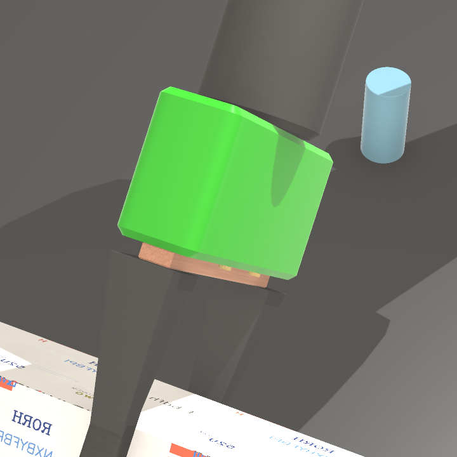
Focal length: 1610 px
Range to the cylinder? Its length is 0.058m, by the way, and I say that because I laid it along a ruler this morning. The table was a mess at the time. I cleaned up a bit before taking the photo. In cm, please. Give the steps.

True size = 5.8 cm (given)
Opposite edges: (381, 163), (389, 67)
Apparent size = √((389 - 381)² + (163 - 67)²) = 96 px
Depth = focal length · true size / apparent size = 1610 · 5.8 / 96 = 97.3 cm
